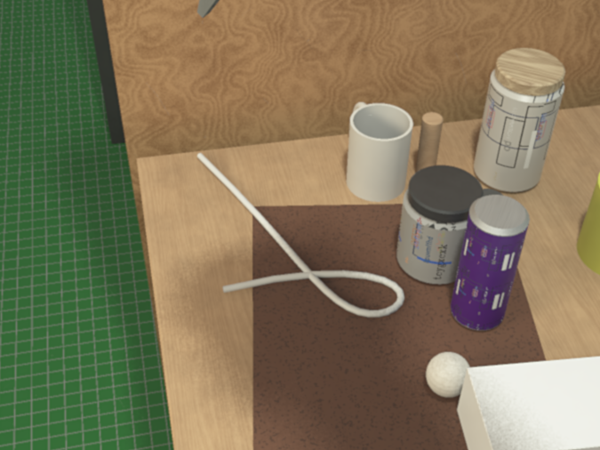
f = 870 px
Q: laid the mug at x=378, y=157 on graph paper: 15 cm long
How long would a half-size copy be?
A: 7.5 cm
